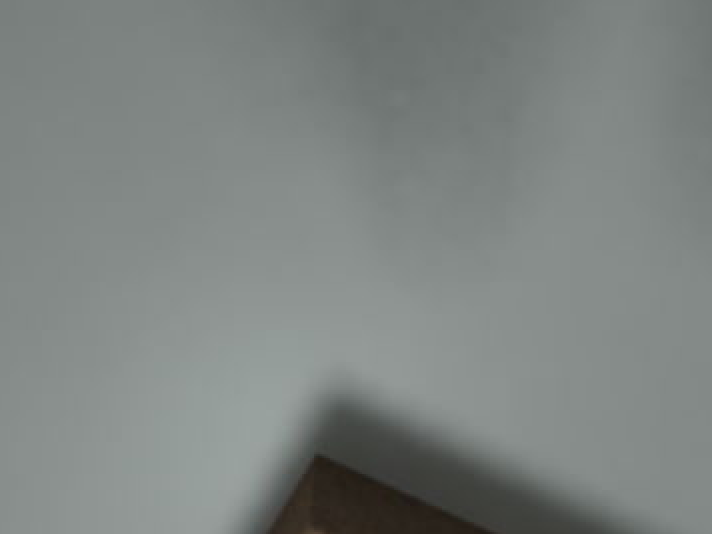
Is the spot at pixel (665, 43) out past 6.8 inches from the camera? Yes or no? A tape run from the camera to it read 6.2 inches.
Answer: No
